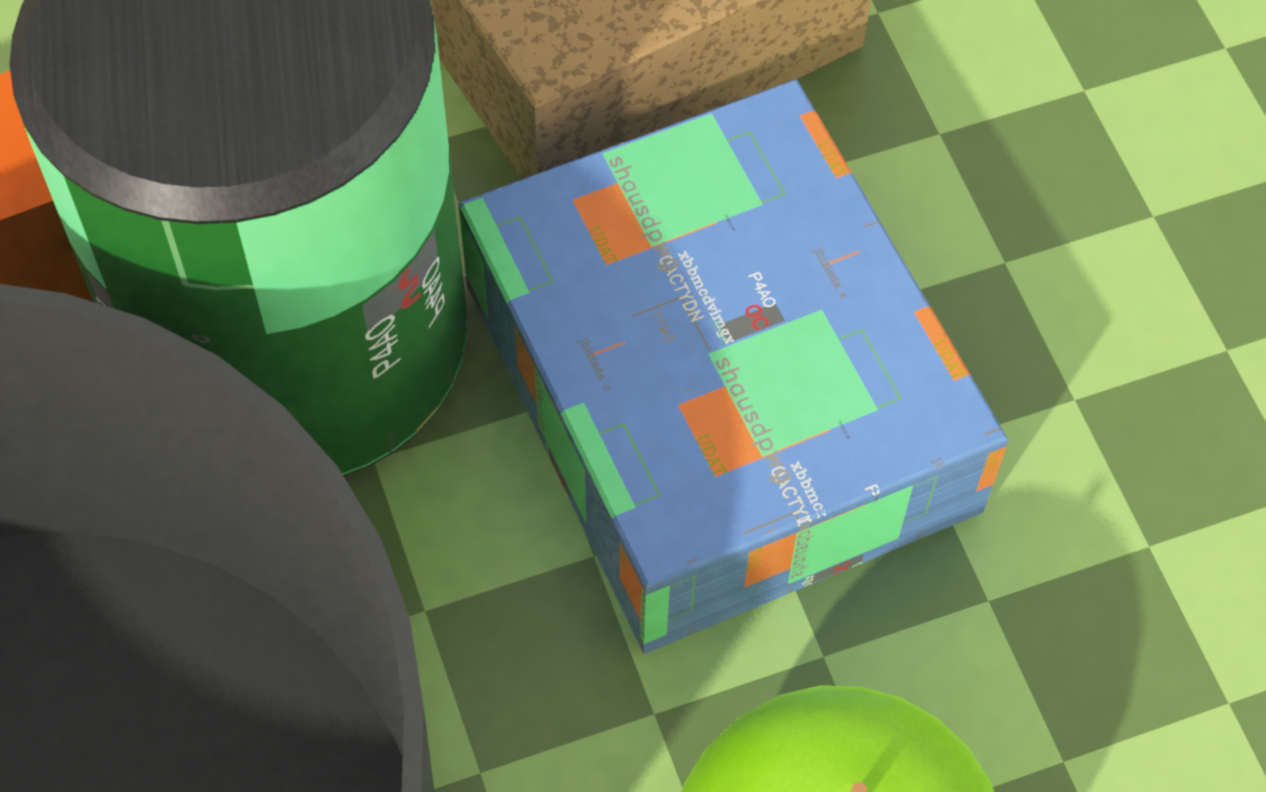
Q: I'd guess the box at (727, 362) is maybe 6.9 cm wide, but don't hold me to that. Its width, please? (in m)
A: Around 0.082 m
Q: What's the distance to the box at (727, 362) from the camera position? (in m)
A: Around 0.448 m
